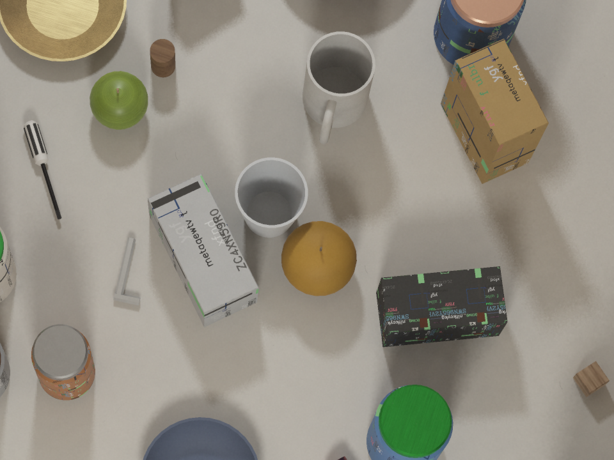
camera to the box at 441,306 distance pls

2.34 m

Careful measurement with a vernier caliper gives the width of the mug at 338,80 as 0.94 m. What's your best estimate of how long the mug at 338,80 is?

0.12 m

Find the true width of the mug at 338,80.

0.94 m can't be right. It looks like about 0.07 m.

